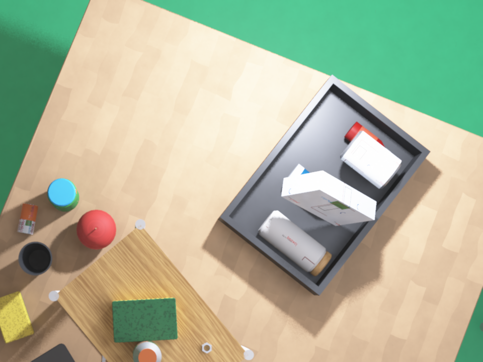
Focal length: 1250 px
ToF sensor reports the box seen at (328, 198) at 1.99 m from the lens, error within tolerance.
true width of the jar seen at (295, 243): 0.05 m
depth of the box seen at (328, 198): 1.99 m
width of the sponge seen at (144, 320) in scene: 0.06 m
